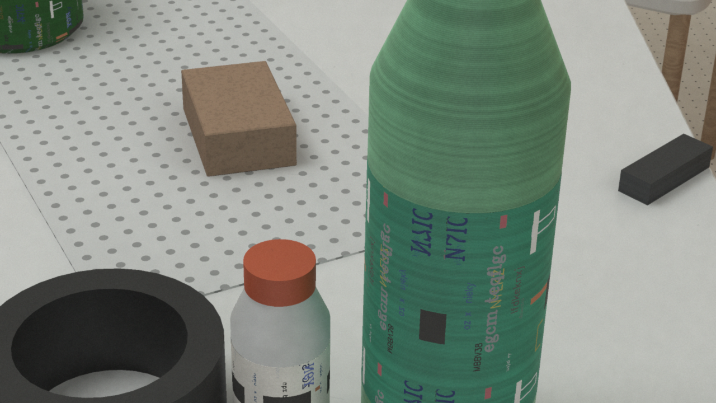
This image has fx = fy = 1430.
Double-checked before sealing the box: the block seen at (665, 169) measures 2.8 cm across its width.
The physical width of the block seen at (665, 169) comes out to 2.8 cm.
